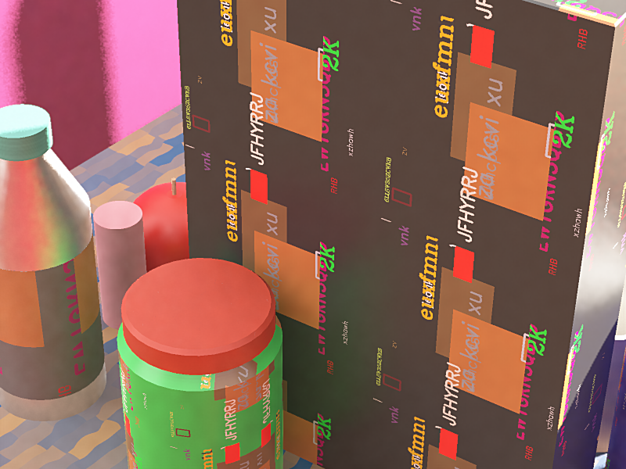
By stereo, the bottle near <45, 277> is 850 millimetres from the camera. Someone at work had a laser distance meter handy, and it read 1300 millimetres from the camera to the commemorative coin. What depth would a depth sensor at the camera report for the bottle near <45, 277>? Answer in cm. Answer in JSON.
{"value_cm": 85}
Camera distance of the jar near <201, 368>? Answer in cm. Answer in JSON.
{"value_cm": 76.5}
